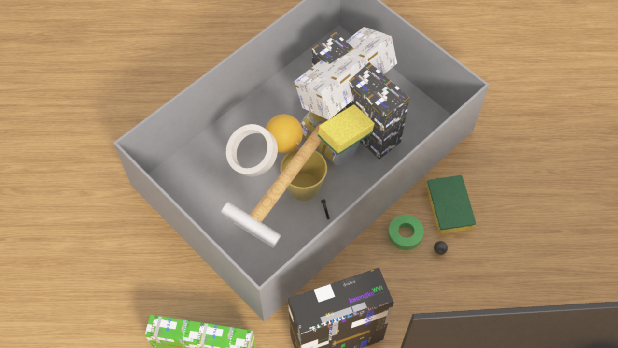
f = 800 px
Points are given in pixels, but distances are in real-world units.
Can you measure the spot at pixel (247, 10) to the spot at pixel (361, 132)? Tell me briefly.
Straight line: 0.49 m.

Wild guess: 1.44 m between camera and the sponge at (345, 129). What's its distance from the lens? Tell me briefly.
1.53 m, roughly.

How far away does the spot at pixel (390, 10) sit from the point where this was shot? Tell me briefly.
It's roughly 1.62 m from the lens.

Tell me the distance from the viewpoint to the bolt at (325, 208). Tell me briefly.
It's roughly 1.58 m from the lens.

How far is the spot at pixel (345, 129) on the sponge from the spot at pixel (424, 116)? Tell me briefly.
It comes to 0.25 m.

